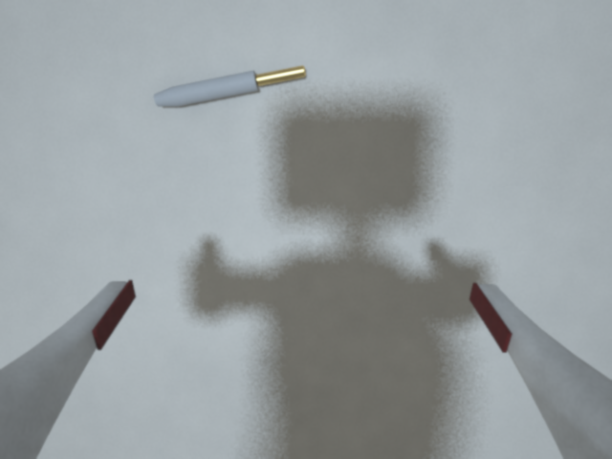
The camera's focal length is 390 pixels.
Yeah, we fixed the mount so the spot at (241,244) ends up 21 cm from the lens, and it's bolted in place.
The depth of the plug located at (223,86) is 18.4 cm.
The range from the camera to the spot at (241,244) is 21 cm.
